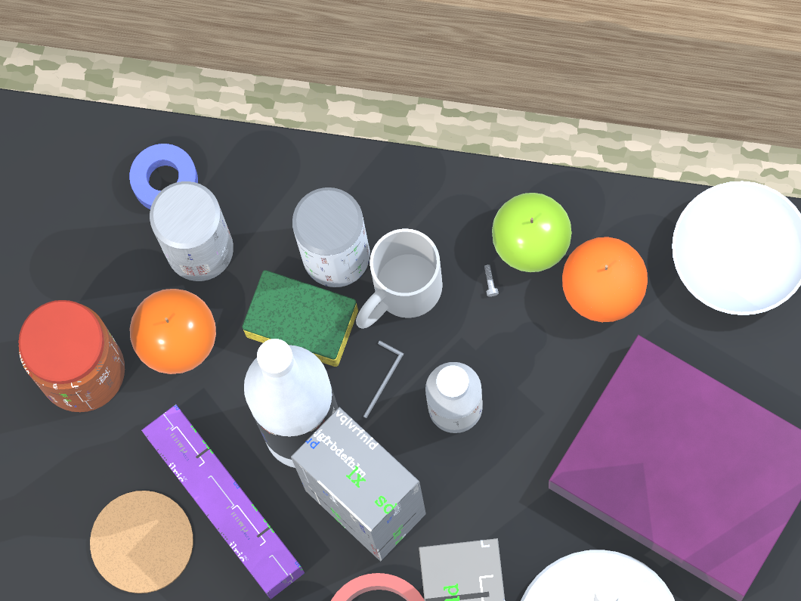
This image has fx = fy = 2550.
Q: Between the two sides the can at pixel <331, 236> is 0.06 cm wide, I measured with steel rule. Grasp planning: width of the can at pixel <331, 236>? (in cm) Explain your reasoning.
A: 0.06 cm can't be right, so I'll go by the picture.
Distance ≈ 237.8 cm
Opposite edges: (298, 245), (364, 229)
Size in pixels = √((364 − 298)² + (245 − 229)²) = 68 px
True size = distance × size in pixels ÷ focal length = 237.8 × 68 ÷ 2550 = 6.3 cm
